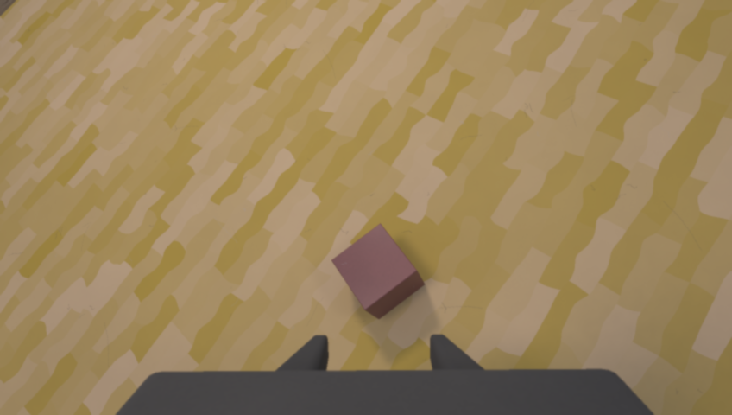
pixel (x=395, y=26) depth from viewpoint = 0.345 metres
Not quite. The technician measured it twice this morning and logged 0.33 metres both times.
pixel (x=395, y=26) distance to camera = 0.33 metres
